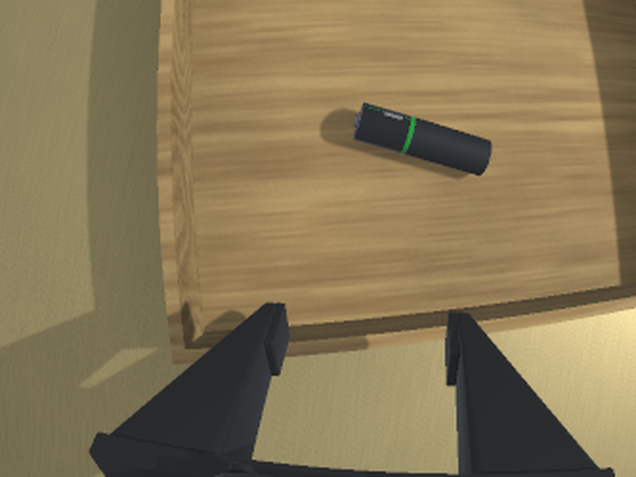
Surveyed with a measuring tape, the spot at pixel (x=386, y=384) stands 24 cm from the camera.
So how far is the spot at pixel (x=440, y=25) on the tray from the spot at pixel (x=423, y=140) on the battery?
6.7 cm
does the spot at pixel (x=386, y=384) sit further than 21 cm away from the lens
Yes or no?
yes
